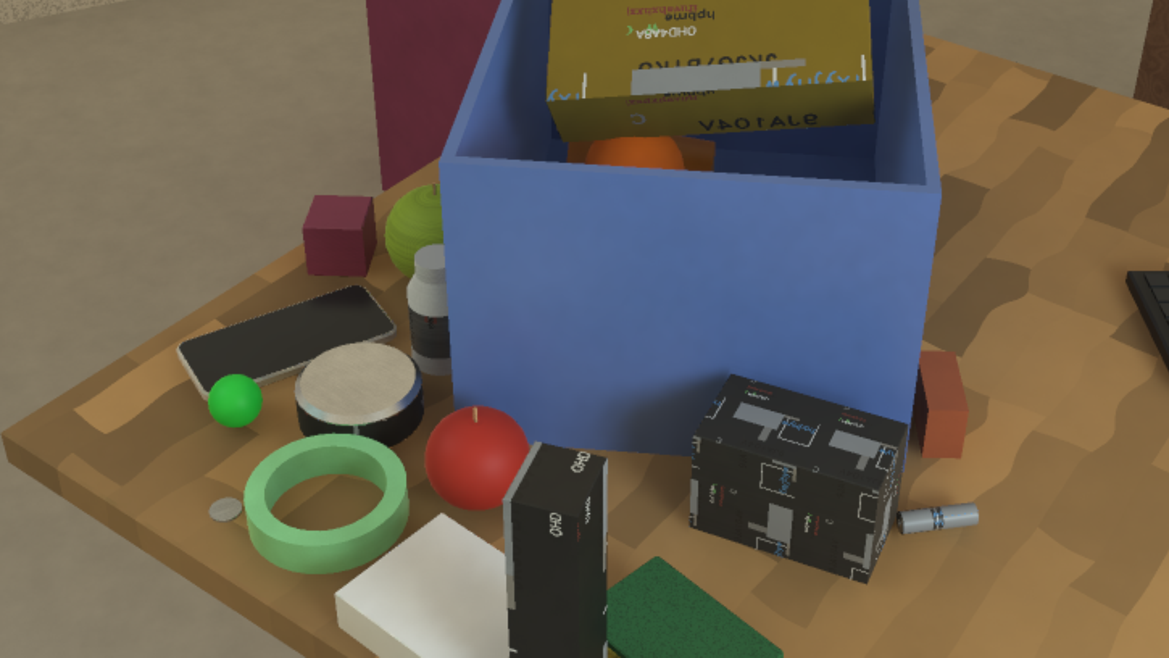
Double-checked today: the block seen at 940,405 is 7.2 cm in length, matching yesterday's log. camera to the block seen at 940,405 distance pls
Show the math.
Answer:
True size = 7.2 cm (given)
Edge pixels: (940, 352), (940, 457)
Size in pixels = 457 - 352 = 105 px
Focal length ≈ 1590 px
Depth = focal length * true size / size in pixels = 1590 * 7.2 / 105 = 109.0 cm
